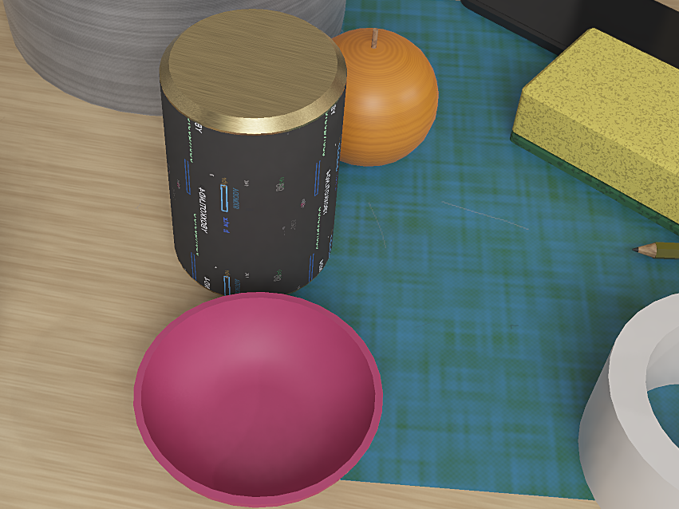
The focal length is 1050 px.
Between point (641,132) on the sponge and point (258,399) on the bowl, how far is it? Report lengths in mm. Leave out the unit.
224

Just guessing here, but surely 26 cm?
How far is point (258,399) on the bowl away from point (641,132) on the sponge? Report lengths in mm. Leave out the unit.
224

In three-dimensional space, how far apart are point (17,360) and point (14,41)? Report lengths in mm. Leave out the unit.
211

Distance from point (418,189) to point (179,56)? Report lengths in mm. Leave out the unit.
160

